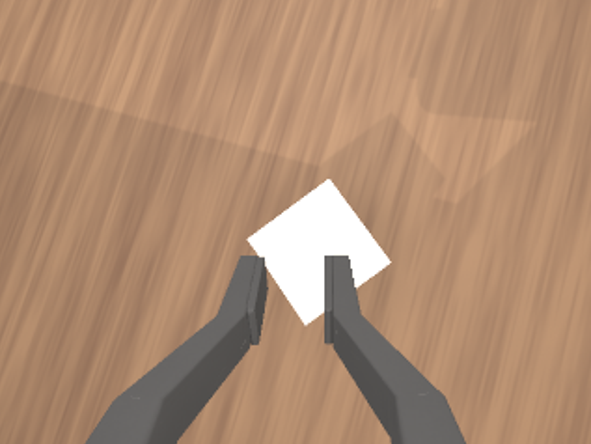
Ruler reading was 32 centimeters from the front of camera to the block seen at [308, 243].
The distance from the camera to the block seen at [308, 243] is 32 centimeters.
